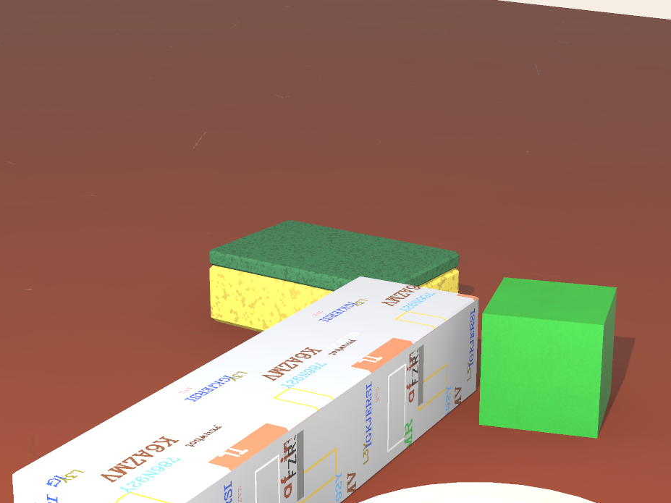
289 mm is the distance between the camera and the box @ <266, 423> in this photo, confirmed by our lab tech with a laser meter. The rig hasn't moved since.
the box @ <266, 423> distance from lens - 289 mm.
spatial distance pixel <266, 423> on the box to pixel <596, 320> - 94 mm.
